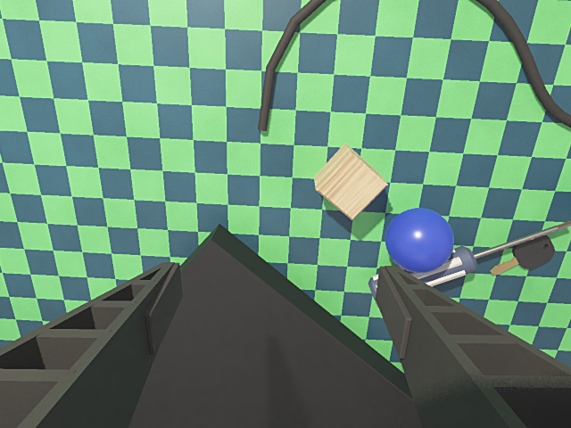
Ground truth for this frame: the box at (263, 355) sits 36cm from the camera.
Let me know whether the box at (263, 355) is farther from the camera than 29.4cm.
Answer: Yes.
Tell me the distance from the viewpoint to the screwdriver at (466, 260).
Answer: 32.8cm.
